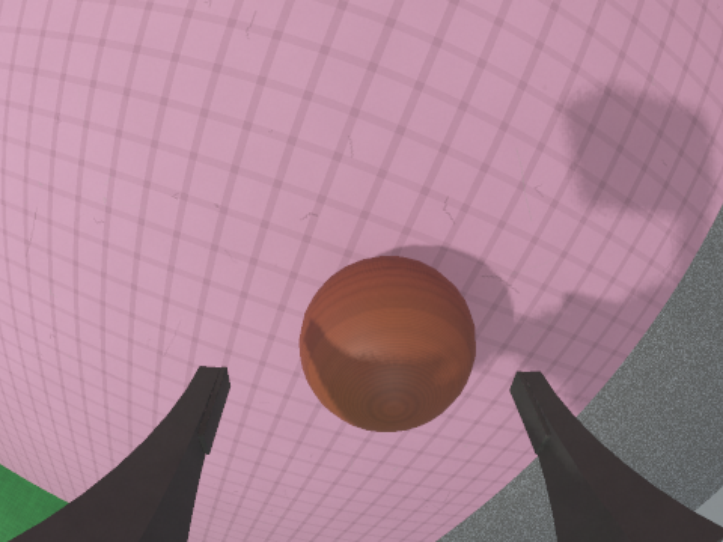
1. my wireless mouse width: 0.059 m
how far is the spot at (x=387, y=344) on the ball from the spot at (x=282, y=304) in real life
The vector from the spot at (x=387, y=344) on the ball to the spot at (x=282, y=304) has a length of 0.075 m.
